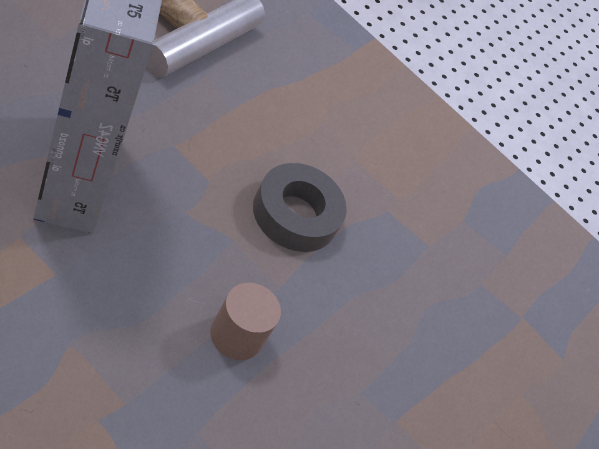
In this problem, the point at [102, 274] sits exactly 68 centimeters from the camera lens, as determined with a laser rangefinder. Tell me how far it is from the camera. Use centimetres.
68 centimeters

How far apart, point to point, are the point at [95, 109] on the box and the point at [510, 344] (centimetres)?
35.8 centimeters

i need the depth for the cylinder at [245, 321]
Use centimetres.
65.1 centimeters

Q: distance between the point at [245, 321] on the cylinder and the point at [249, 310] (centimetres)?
0.9 centimeters

